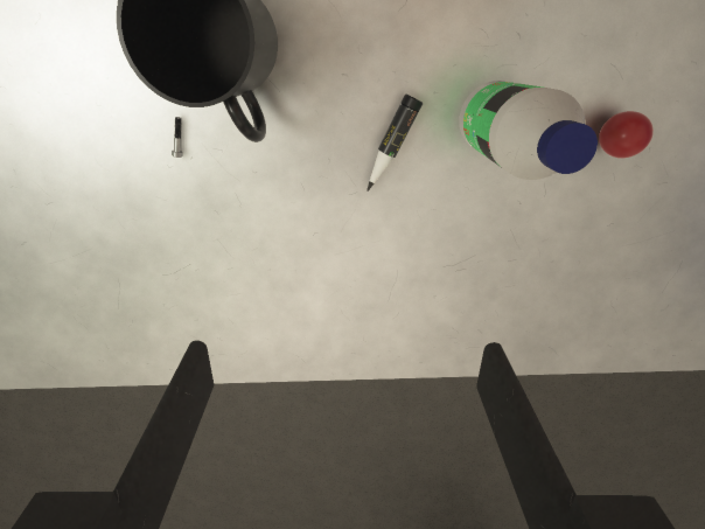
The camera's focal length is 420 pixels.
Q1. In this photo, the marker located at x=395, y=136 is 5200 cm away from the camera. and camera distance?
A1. Roughly 37.4 cm. The 5200 cm figure must have the wrong number or unit.

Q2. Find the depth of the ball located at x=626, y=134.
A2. Around 35.9 cm

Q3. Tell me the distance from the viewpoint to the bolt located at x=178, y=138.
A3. Around 38.1 cm

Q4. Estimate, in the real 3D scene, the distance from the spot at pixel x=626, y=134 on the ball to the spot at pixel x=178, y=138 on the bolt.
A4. Around 39.1 cm

